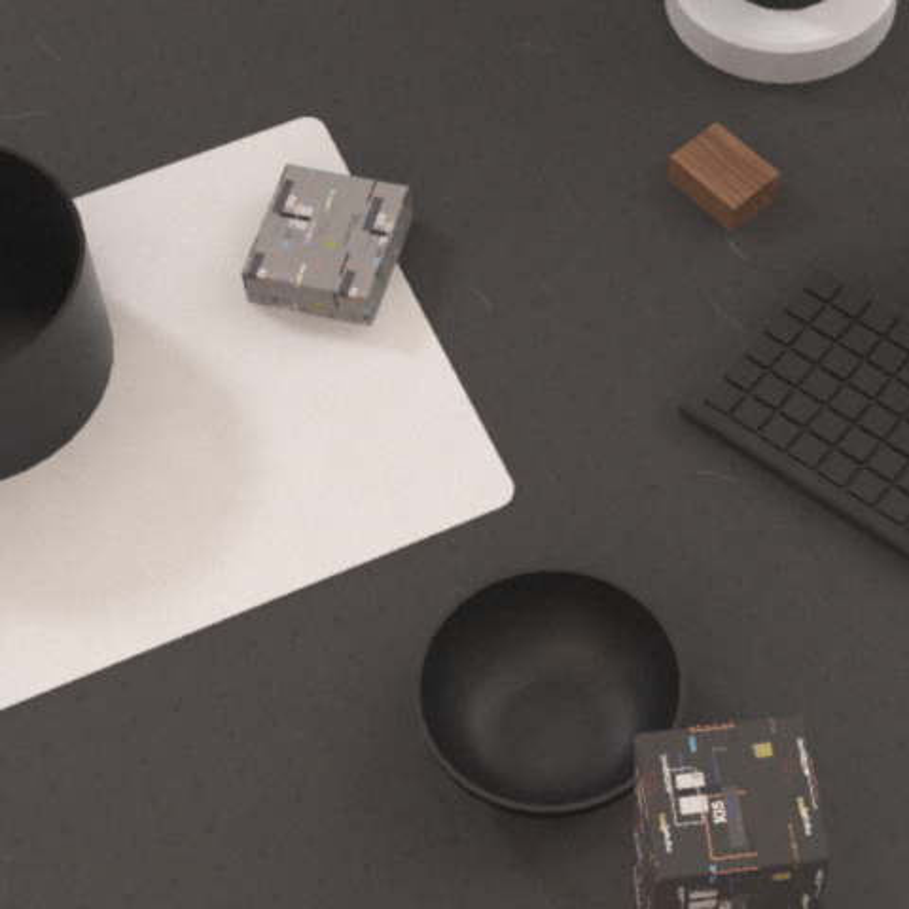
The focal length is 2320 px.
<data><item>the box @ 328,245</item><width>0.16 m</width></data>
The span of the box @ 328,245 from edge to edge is 0.16 m.
